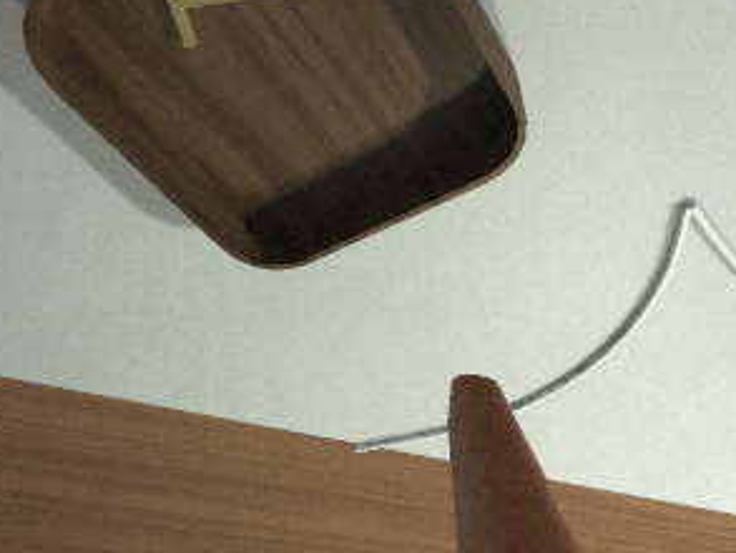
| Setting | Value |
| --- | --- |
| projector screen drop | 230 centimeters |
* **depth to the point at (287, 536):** 56.6 centimeters.
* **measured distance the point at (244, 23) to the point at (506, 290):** 17.2 centimeters.
